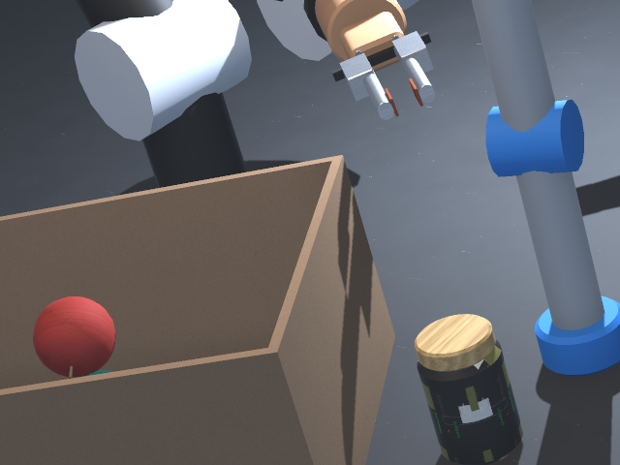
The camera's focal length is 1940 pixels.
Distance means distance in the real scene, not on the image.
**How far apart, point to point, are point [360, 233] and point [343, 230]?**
approx 0.05m

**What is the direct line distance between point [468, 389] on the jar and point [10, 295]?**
Roughly 0.46m in a straight line.

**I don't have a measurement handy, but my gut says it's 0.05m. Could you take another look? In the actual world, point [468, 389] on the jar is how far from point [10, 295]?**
Estimated: 0.46m.

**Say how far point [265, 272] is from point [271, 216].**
About 0.05m, straight-line.

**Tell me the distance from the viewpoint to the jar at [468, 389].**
About 1.37m.

